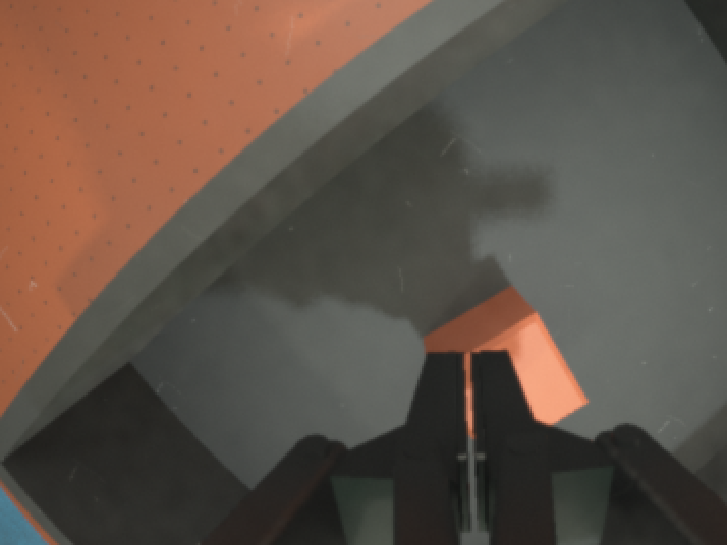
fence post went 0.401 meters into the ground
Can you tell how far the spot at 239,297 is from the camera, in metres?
0.143
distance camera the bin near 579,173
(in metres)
0.126
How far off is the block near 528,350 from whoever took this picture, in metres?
0.108
